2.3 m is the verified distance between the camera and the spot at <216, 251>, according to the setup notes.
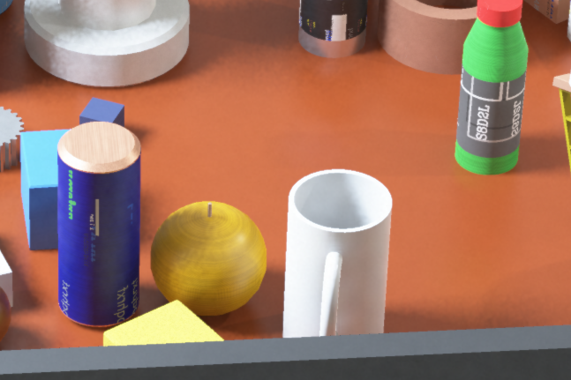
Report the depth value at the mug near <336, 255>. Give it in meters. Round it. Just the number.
2.2
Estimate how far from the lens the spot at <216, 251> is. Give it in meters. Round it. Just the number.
2.3
